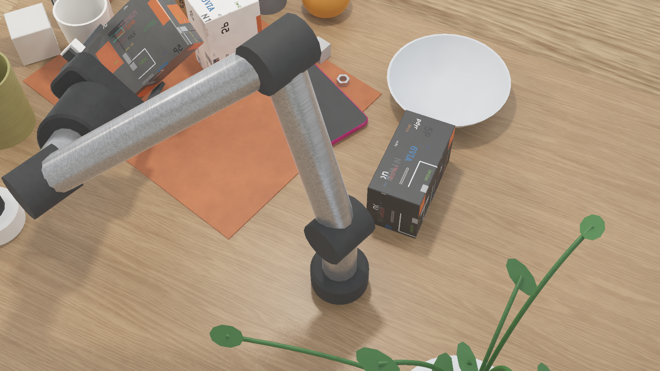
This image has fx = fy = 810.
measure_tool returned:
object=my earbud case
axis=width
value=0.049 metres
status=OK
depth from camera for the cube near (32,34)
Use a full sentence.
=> Along the camera's viewing axis, the cube near (32,34) is 1.125 metres out.
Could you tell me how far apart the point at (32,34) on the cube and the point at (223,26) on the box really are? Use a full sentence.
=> A straight line from the point at (32,34) on the cube to the point at (223,26) on the box would be 0.284 metres long.
